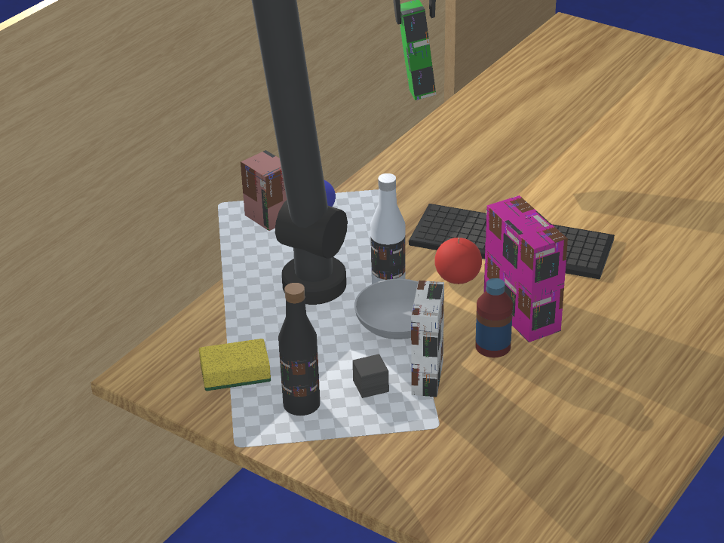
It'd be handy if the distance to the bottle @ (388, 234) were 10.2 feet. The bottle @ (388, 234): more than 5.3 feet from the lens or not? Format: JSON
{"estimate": true}
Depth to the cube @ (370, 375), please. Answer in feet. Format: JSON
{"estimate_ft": 7.6}
